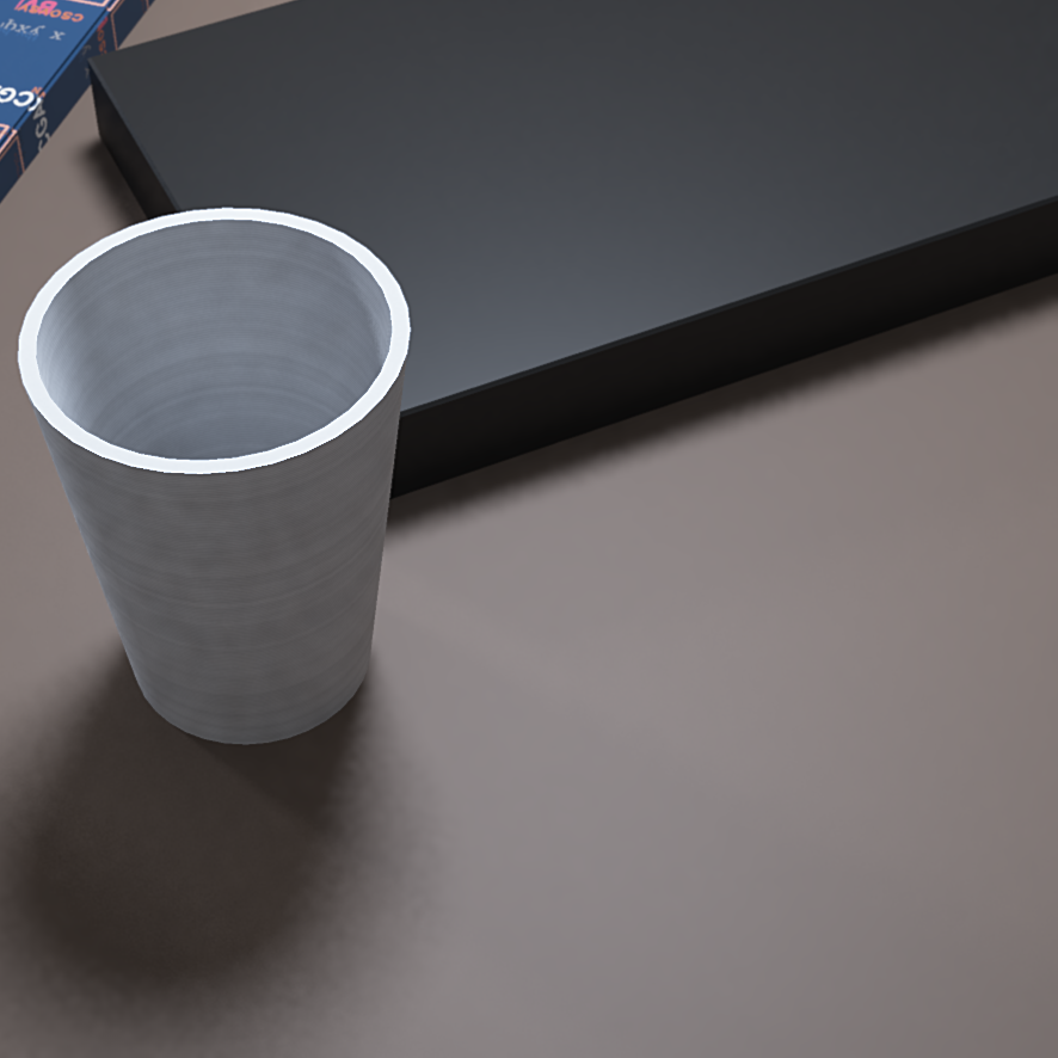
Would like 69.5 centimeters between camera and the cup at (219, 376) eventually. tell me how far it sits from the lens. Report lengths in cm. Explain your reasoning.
Physical span: about 9.7 cm
Edge pixels: (166, 216), (350, 697)
Span in pixels = sqrt((350 - 166)^2 + (697 - 216)^2) = 515 px
Focal length: about 2320 px
Distance = focal length * physical span / span in pixels = 2320 * 9.7 / 515 = 43.7 cm
